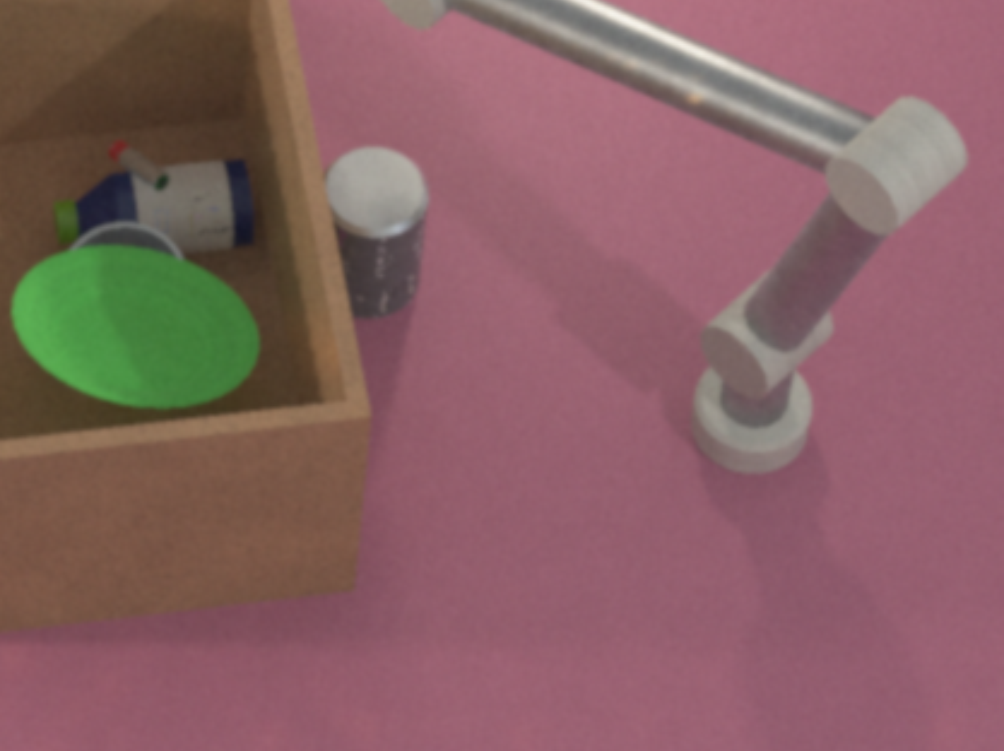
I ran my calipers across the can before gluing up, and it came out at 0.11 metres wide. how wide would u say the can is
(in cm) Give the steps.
Physical size = 11.0 cm (your figure)
Answer: 11.0 cm
